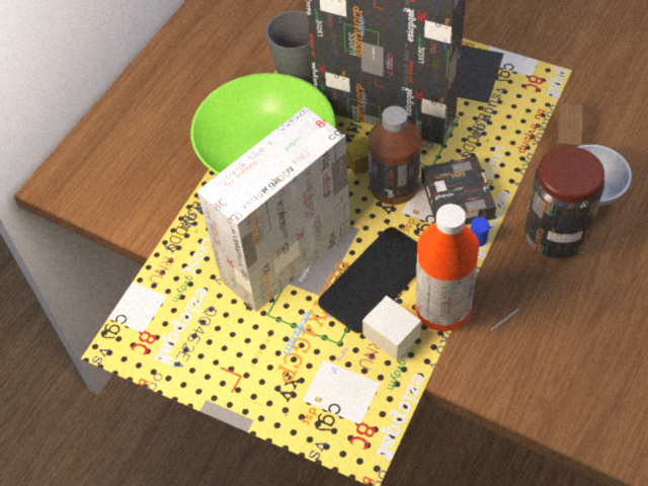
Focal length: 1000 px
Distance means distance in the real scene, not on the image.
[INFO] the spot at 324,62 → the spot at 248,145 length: 16 cm
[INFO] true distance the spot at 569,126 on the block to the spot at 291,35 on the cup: 40 cm
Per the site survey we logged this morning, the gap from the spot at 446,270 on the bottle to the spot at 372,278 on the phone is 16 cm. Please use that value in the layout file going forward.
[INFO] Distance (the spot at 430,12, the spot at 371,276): 31 cm
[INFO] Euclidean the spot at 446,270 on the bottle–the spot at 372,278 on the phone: 16 cm
